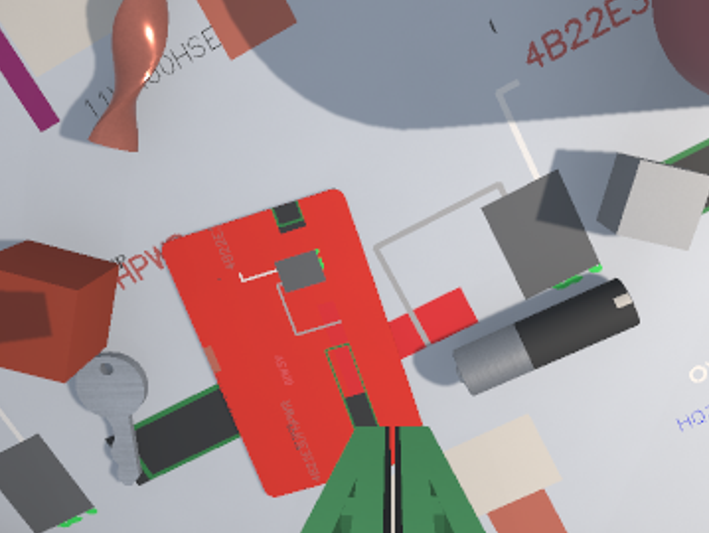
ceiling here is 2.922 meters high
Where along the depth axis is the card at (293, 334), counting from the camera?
0.198 meters
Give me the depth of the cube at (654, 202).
0.163 meters
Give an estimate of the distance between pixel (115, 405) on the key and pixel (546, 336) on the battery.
0.127 meters
